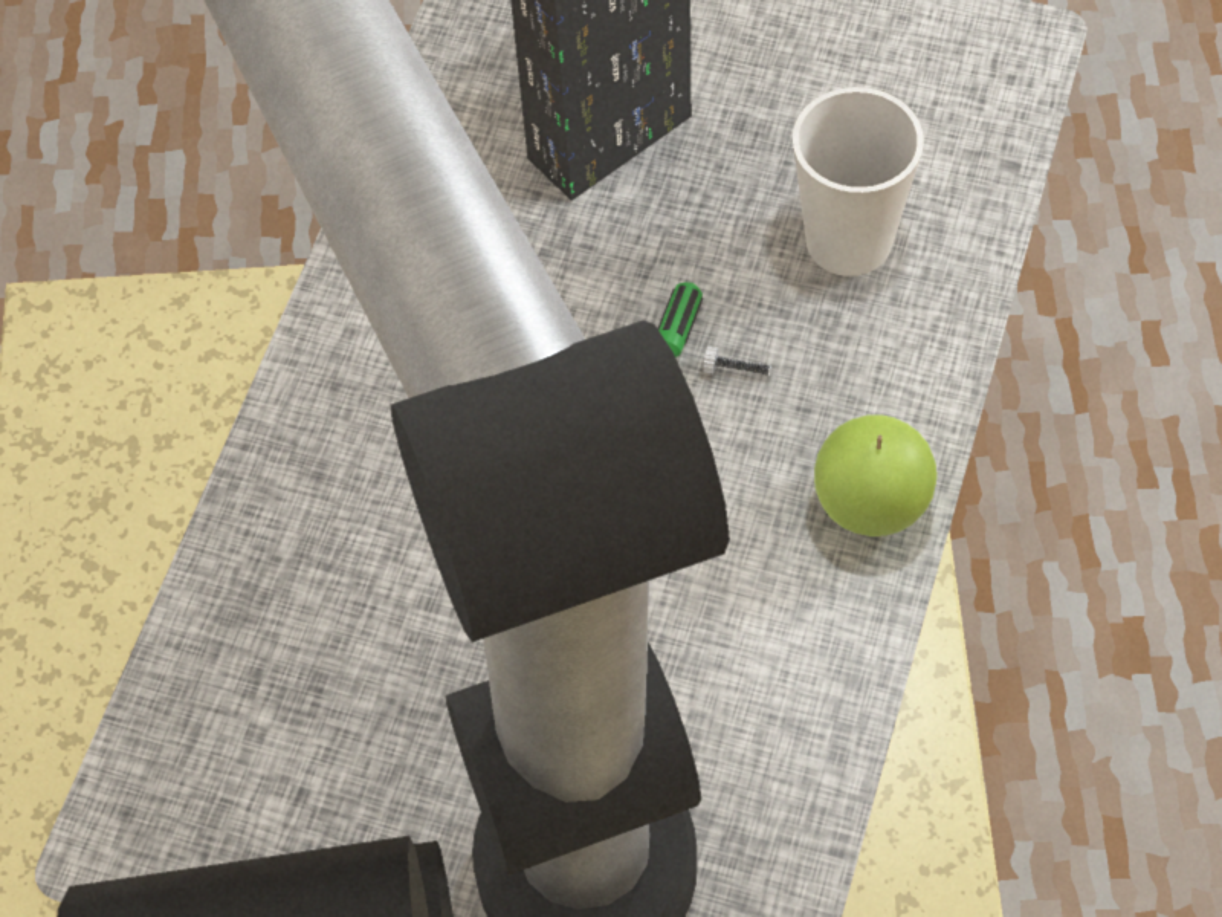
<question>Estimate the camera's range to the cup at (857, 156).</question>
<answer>Around 1.33 m</answer>
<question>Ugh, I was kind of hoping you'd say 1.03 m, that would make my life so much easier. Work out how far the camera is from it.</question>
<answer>Around 1.33 m</answer>
